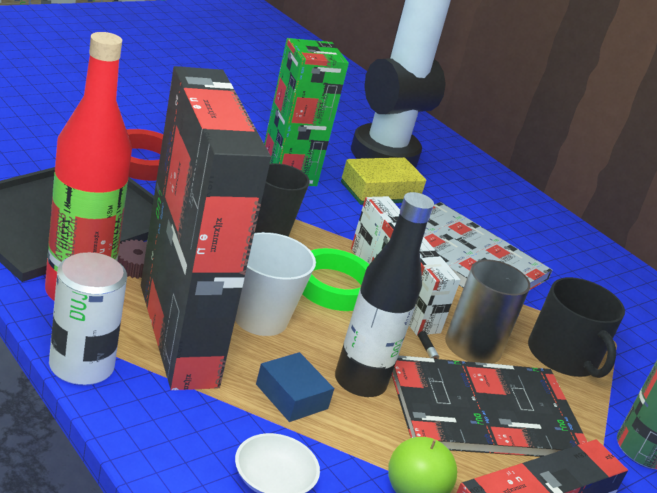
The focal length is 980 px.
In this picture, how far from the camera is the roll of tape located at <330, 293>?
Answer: Around 1171 mm.
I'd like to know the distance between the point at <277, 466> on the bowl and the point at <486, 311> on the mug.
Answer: Around 324 mm.
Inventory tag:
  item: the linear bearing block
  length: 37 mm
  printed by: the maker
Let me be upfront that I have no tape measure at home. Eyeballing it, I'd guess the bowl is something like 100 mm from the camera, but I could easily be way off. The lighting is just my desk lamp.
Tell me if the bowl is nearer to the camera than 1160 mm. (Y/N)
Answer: Y.
